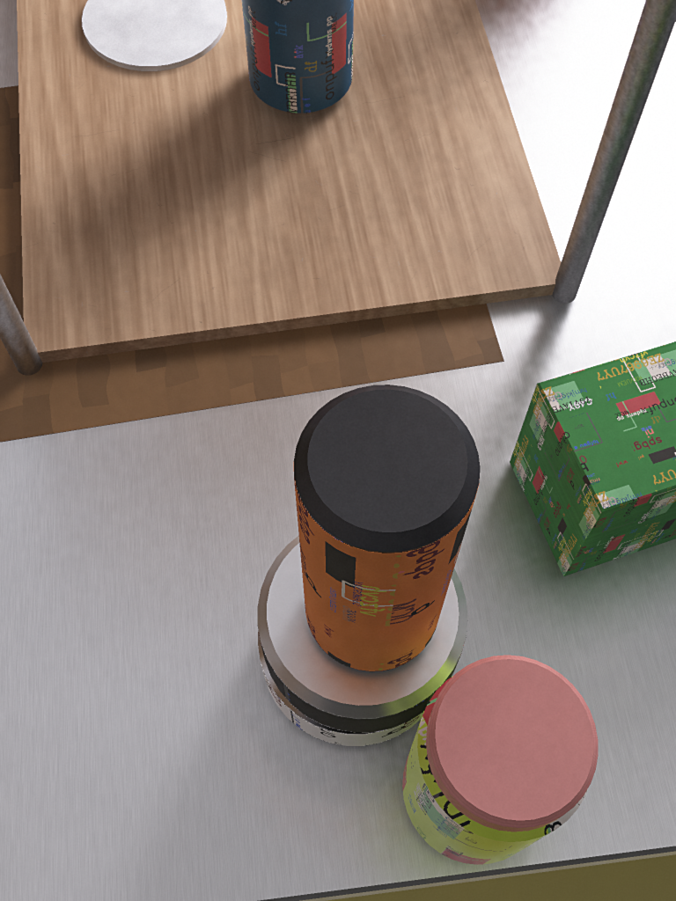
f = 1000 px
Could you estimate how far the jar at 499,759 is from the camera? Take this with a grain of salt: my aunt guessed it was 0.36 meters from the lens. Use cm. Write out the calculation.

Physical span ≈ 6.1 cm
Edge pixels: (416, 732), (585, 792)
Span in the image = √((585 − 416)² + (792 − 732)²) = 179 px
Distance = focal length × physical span / span in the image = 1000 × 6.1 / 179 = 34.1 cm
